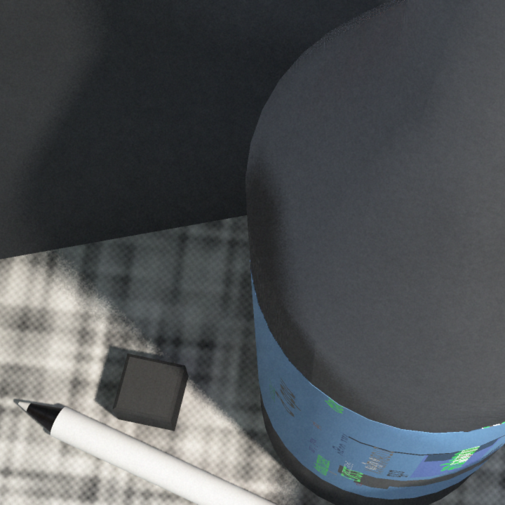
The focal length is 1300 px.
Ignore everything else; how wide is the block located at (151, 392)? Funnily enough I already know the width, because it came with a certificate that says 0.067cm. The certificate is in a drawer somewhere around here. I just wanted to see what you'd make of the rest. That 0.067cm doesn't fit this picture. I'd estimate 1.9cm.
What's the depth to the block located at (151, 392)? Approximately 38.3cm.
